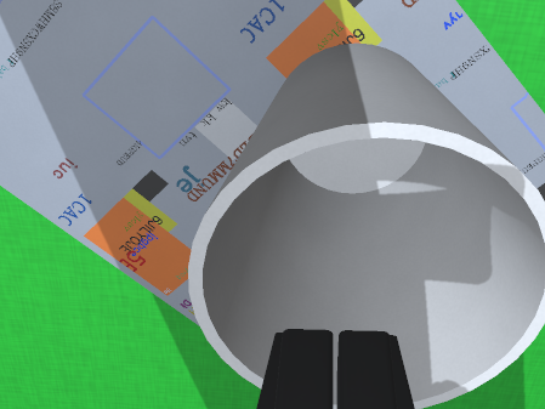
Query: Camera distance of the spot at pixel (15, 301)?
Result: About 27.6 centimetres.
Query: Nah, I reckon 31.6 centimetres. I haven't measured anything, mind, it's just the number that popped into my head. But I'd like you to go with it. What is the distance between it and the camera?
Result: About 27.6 centimetres.
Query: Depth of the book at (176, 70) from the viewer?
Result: About 19.4 centimetres.
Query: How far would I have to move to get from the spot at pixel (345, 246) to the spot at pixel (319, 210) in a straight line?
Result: About 1.7 centimetres.
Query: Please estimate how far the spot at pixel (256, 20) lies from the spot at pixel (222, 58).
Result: About 1.7 centimetres.
